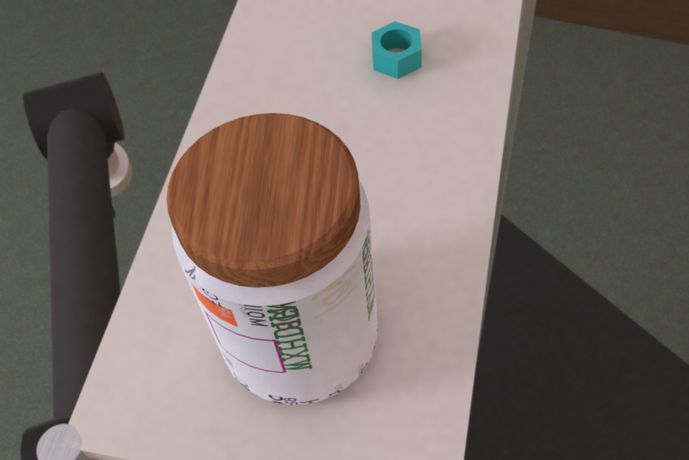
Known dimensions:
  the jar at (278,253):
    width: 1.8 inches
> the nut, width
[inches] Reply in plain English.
0.7 inches
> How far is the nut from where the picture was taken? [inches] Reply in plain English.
12.6 inches from the camera.
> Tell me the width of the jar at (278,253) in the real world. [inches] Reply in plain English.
You said it's 1.8 inches.
